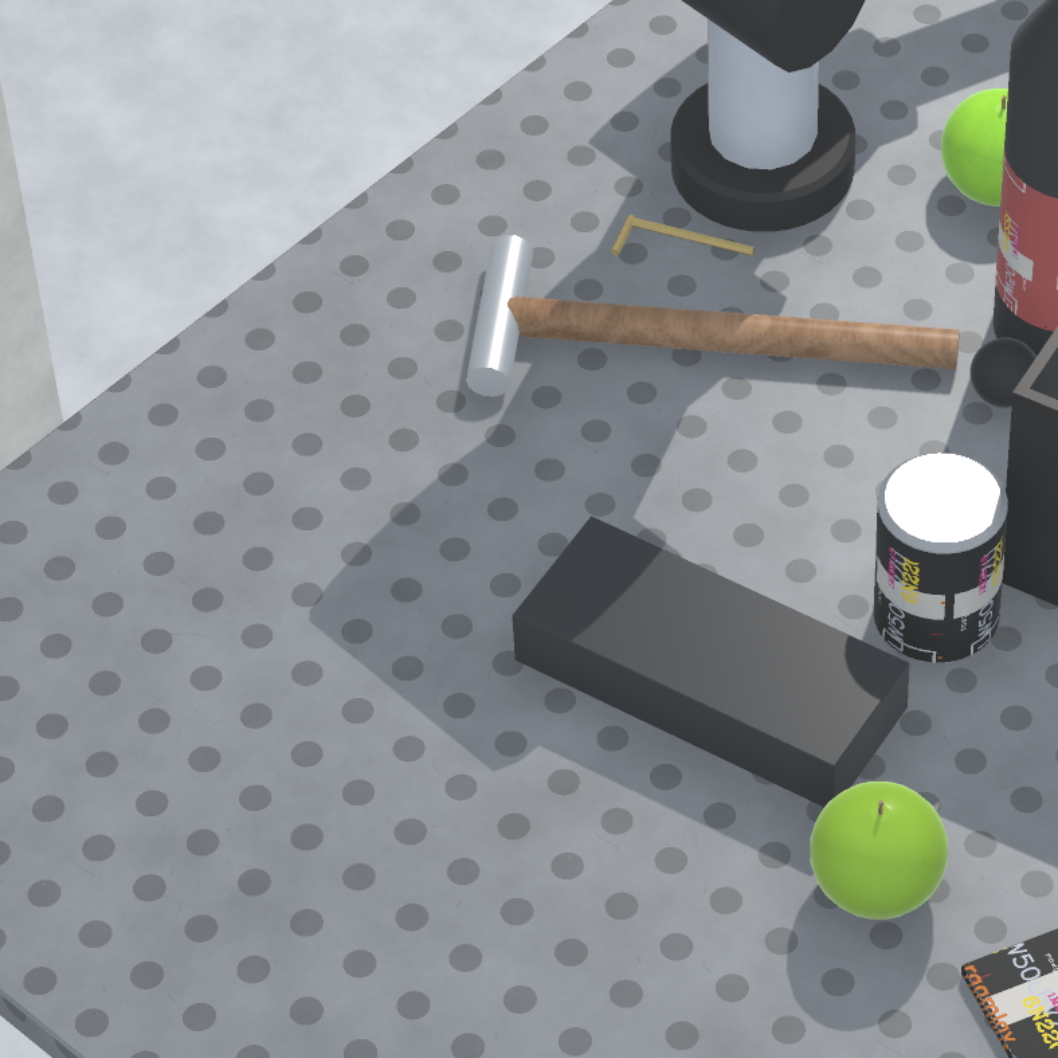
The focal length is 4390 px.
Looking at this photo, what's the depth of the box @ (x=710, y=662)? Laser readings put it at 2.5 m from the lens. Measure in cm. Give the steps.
Distance from the camera ≈ 250.0 cm (your figure)
So the depth is 250.0 cm.
